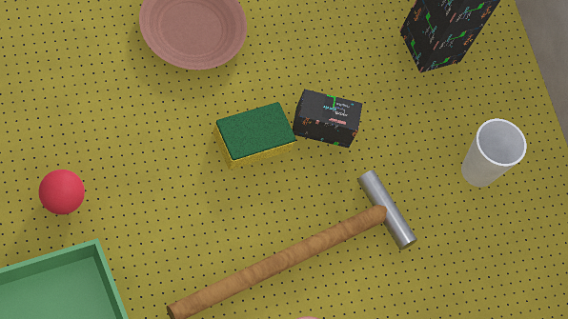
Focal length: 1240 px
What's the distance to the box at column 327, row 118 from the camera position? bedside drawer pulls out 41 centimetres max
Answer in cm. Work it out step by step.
Actual size ~ 8.6 cm
Edges: (295, 111), (358, 126)
Size in the image = sqrt((358 - 295)**2 + (126 - 111)**2) = 65 px
Distance from the camera = focal length * actual size / size in the image = 1240 * 8.6 / 65 = 164.1 cm
